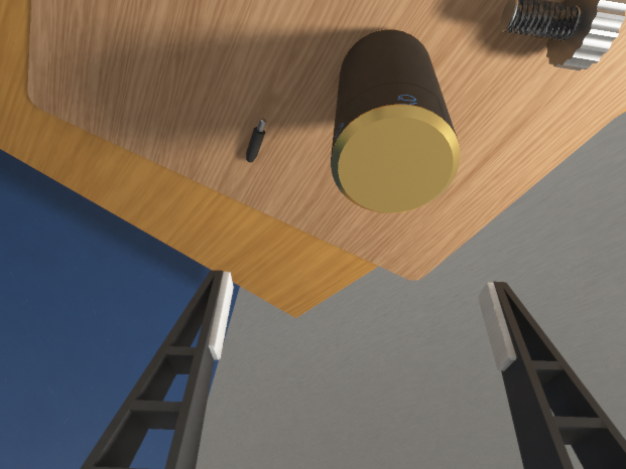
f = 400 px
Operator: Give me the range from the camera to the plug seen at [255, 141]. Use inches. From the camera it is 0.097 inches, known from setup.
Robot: 0.097 inches can't be right. It looks like about 13.1 inches.
